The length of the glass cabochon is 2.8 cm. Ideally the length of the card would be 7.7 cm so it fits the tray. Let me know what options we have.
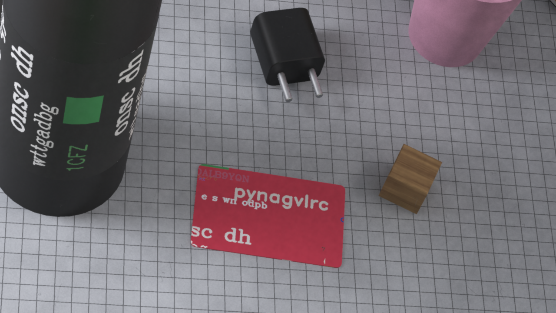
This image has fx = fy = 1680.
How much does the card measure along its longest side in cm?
8.6 cm.
